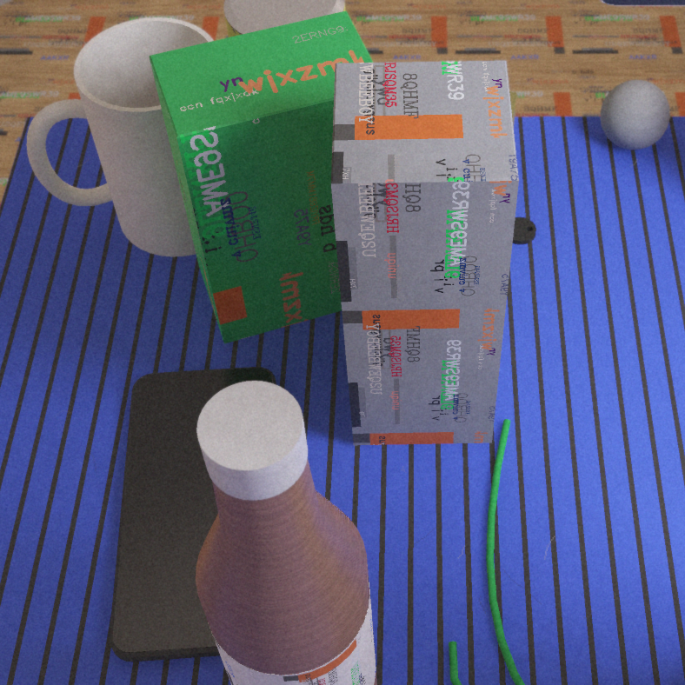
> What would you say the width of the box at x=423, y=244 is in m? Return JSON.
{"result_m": 0.071}
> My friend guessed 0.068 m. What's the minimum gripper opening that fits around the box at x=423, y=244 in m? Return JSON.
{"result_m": 0.071}
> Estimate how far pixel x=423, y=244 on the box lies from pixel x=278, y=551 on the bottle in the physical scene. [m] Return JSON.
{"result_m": 0.158}
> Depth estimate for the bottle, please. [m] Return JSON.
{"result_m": 0.348}
